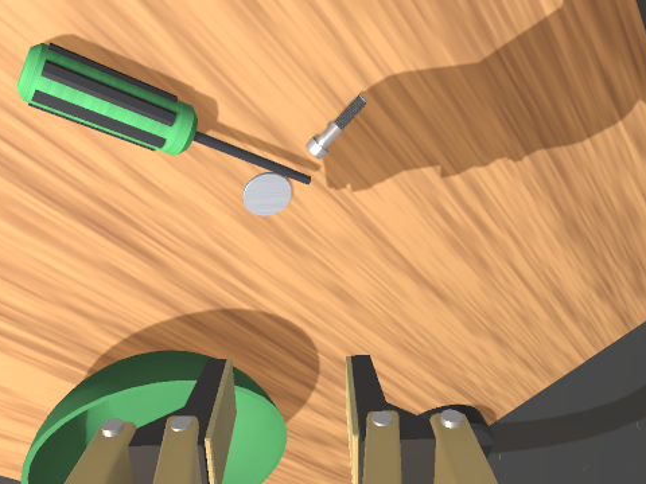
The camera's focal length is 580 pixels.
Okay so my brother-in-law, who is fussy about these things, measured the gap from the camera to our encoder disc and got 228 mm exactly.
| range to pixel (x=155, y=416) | 336 mm |
